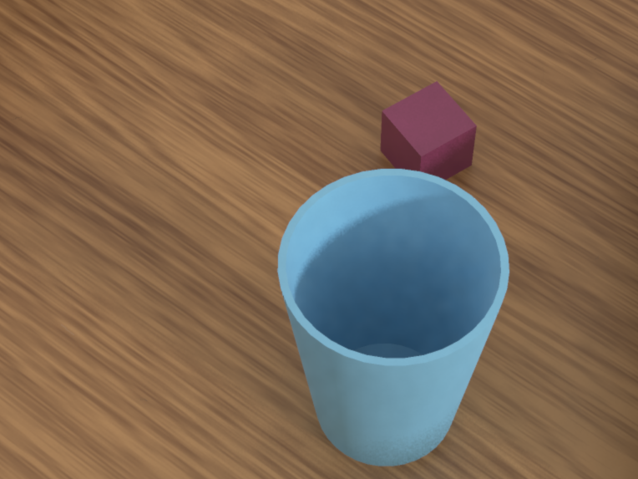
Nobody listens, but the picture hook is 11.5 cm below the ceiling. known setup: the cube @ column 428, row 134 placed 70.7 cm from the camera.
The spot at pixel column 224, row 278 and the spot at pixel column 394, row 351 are 8.5 cm apart.
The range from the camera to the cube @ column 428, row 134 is 70.7 cm.
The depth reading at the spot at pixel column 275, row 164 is 73.6 cm.
